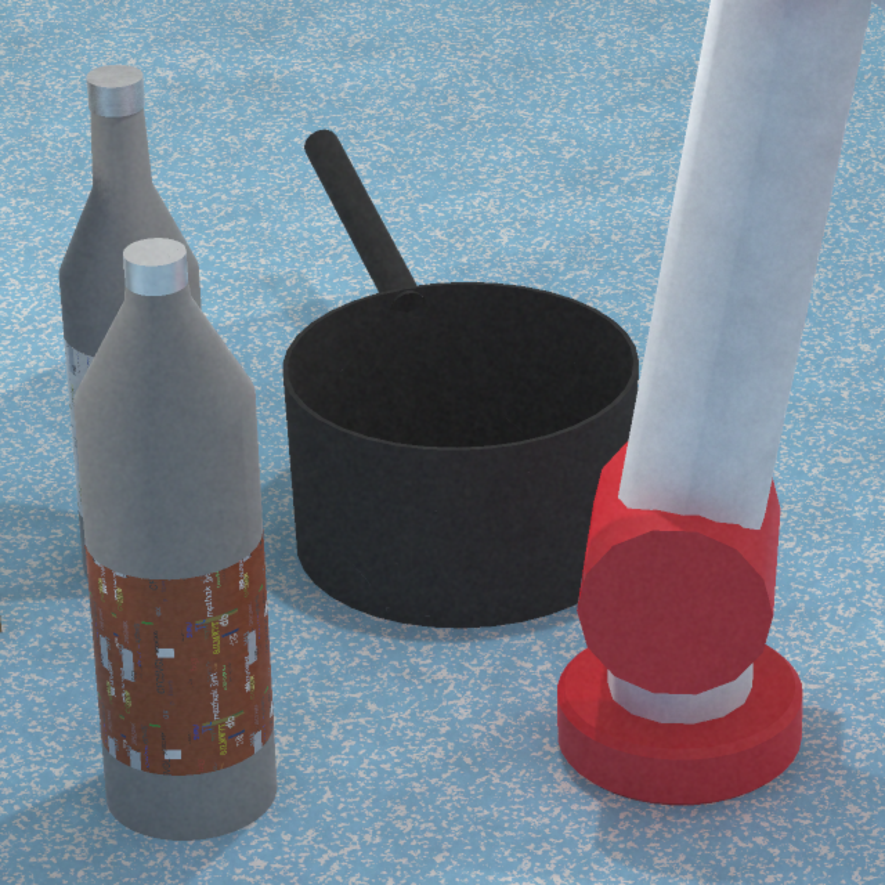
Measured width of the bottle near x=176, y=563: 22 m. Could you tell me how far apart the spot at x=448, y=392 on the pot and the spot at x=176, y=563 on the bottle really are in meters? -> 0.42 m
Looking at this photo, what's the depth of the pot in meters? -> 2.22 m
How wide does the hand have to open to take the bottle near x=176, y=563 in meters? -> It looks closer to 0.09 m, so I'd double-check that 22 m.
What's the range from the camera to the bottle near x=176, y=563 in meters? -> 1.82 m
